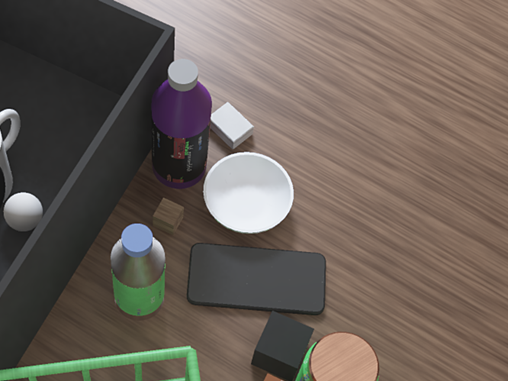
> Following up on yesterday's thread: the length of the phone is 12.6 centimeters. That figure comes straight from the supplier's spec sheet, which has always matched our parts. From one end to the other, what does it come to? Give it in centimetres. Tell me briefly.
12.6 centimeters.
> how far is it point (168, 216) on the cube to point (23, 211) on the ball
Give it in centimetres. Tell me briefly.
Straight line: 13.2 centimeters.
